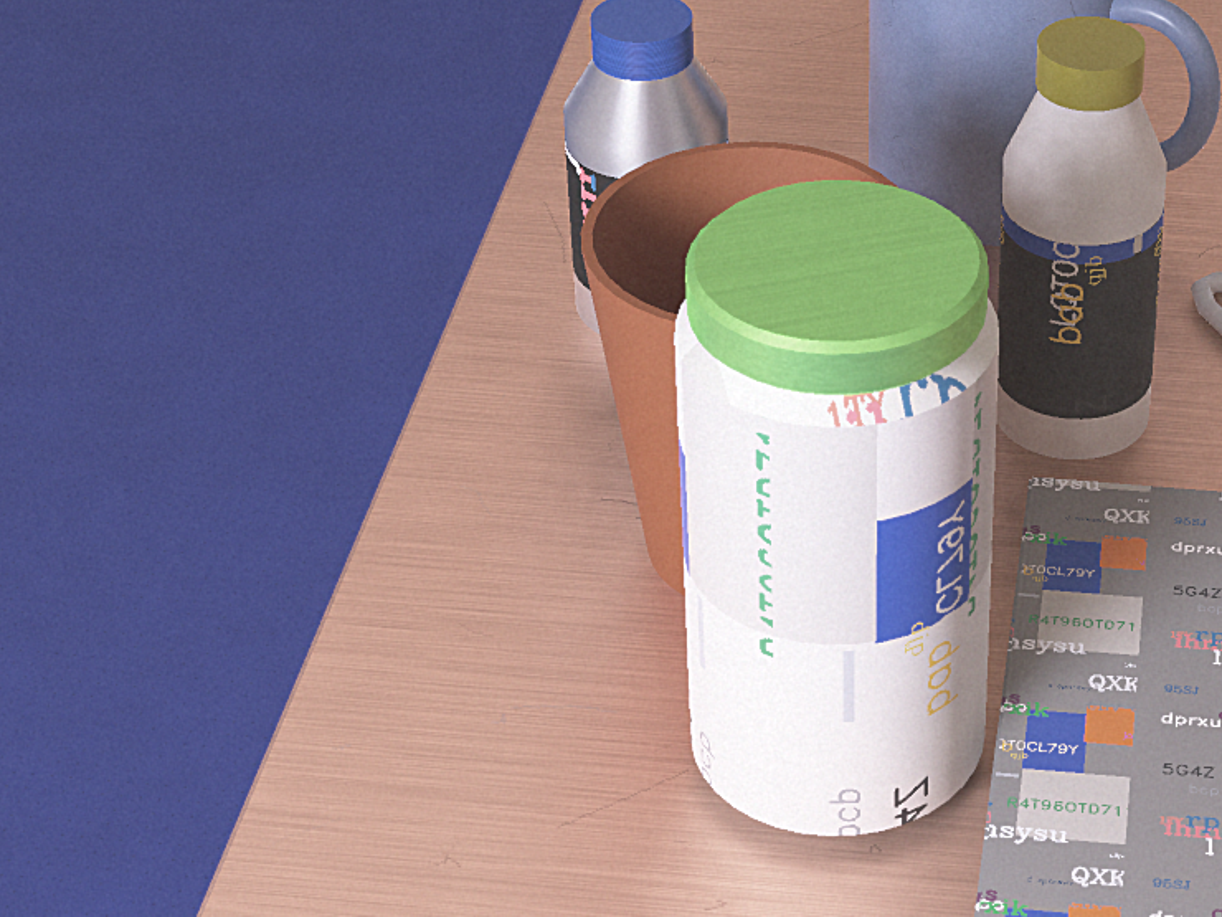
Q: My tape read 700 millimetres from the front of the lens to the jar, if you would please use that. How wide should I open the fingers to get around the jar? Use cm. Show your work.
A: Depth = 70.0 cm (your figure)
Edges: (682, 508), (991, 508)
Span in the image = 991 - 682 = 309 px
Focal length ≈ 2960 px
Real span = depth · span in the image / focal length = 70.0 · 309 / 2960 = 7.3 cm
